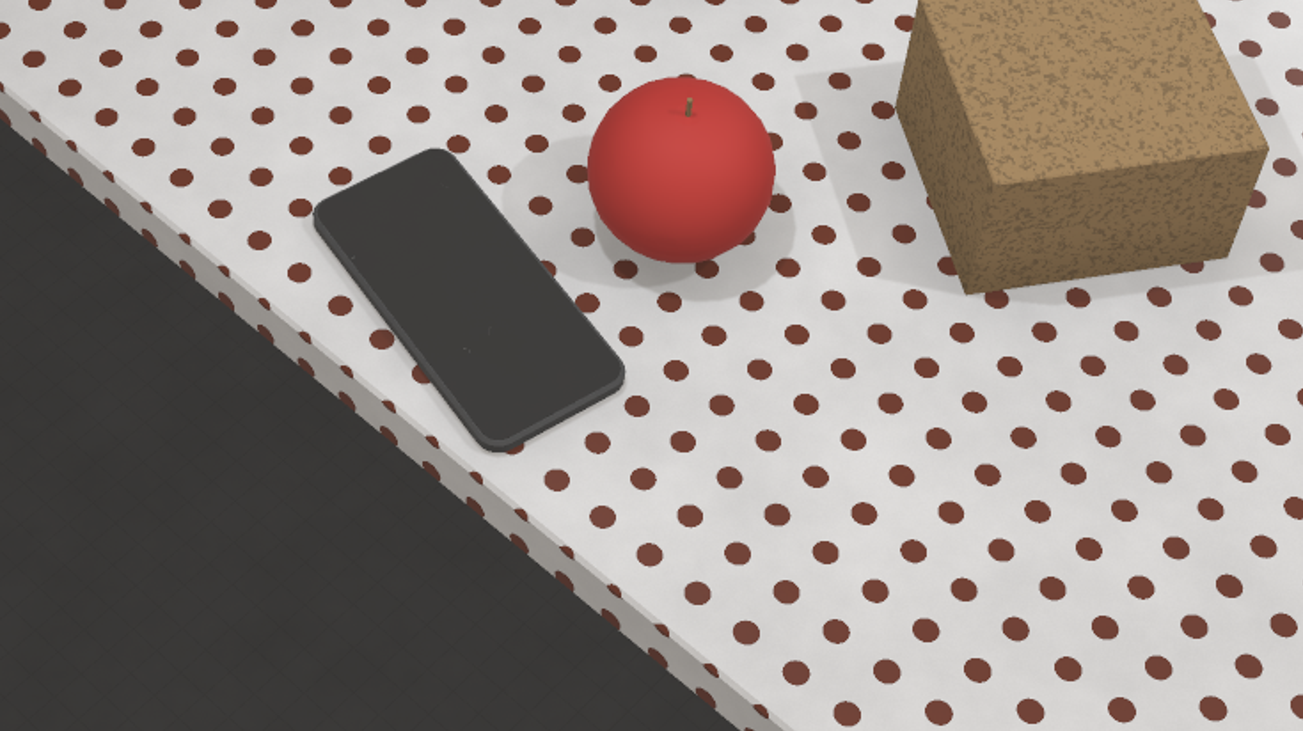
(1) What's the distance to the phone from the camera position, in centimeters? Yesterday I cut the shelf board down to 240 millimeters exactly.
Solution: Close to 119.7 cm.
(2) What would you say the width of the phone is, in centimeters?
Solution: Around 7.3 cm across.
